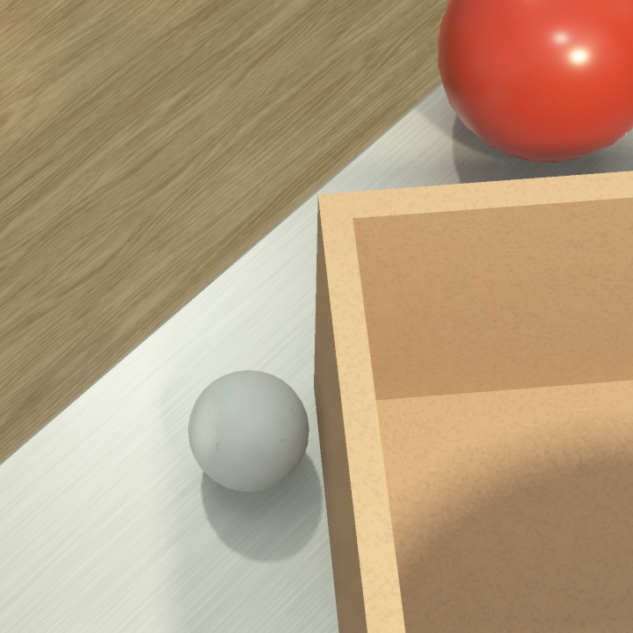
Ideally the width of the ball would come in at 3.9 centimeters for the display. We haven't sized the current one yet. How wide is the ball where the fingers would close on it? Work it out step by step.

Depth ≈ 41.3 cm
Edge pixels: (188, 430), (308, 430)
Apparent size = 308 - 188 = 120 px
Focal length ≈ 1280 px
Real size = depth * apparent size / focal length = 41.3 * 120 / 1280 = 3.9 cm
